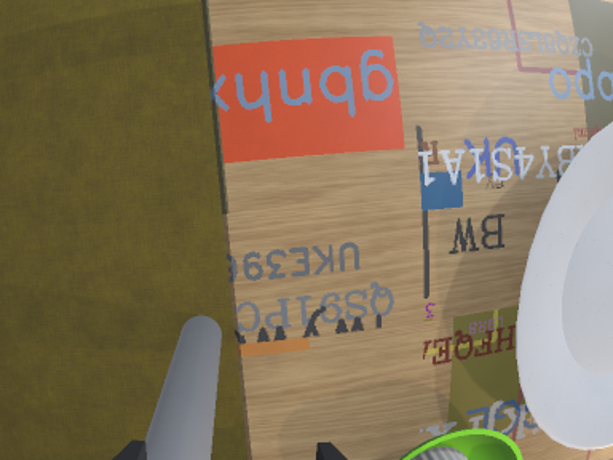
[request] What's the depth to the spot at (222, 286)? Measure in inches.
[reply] 39.3
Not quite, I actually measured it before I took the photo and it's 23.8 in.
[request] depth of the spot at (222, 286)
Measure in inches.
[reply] 23.8
